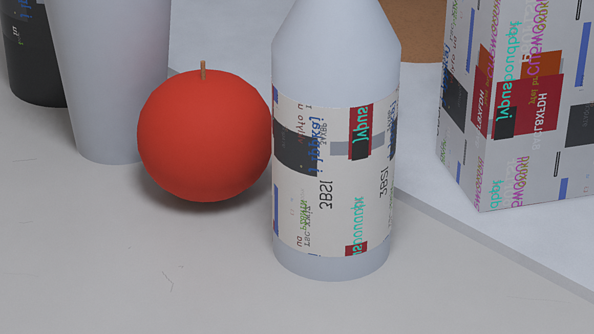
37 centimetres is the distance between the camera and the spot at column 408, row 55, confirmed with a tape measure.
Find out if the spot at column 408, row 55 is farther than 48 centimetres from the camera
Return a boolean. false
